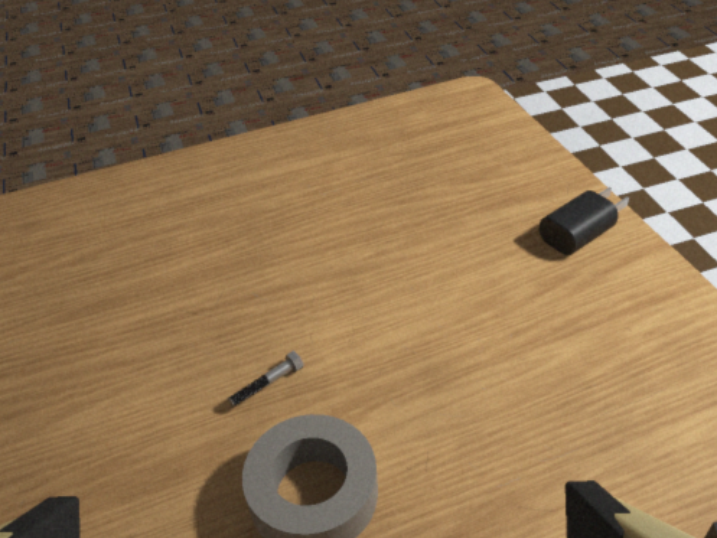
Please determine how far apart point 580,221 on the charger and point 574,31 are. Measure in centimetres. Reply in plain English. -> About 201 cm apart.
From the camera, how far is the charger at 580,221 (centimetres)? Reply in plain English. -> Somewhere near 41.4 cm.
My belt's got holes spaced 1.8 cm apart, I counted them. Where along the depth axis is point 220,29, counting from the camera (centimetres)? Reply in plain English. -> Approximately 233.9 cm.
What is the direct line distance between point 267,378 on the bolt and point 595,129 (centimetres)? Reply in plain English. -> About 30 cm.
